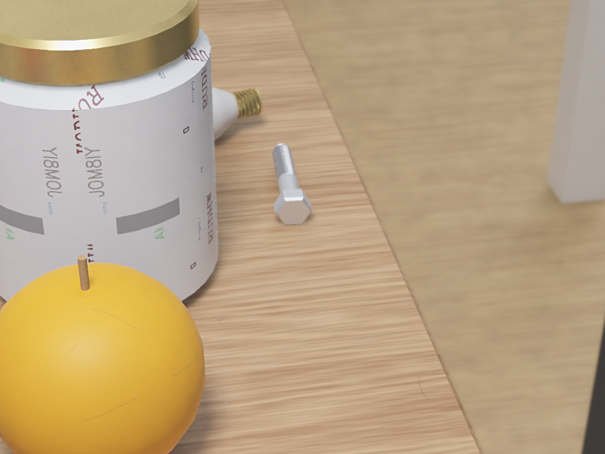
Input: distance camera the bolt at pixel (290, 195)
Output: 47.1 cm
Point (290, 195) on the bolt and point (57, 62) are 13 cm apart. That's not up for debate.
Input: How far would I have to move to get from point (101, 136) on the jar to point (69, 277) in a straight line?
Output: 5.1 cm
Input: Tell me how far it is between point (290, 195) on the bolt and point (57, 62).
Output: 13 cm
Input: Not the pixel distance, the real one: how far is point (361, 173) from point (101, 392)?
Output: 195.9 cm
